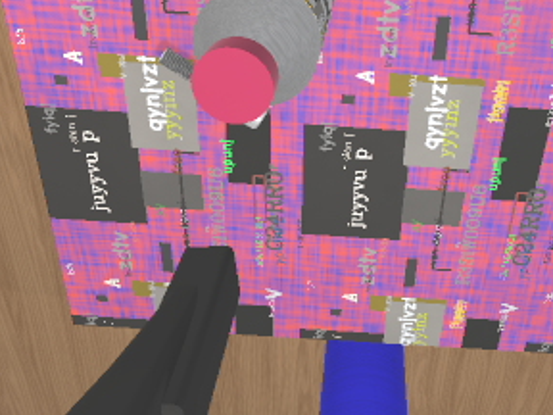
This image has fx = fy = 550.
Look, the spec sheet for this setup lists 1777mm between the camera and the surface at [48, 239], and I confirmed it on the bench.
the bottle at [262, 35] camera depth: 223mm
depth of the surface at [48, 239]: 1777mm
